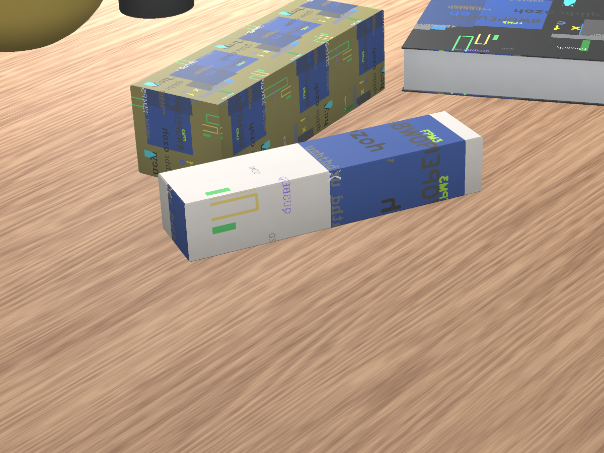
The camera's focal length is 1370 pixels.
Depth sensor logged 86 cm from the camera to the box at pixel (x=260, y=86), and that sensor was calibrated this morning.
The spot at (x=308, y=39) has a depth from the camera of 92 cm.
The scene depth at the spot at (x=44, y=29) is 107 cm.
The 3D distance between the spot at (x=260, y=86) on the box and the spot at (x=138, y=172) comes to 10 cm.
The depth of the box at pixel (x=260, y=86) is 86 cm.
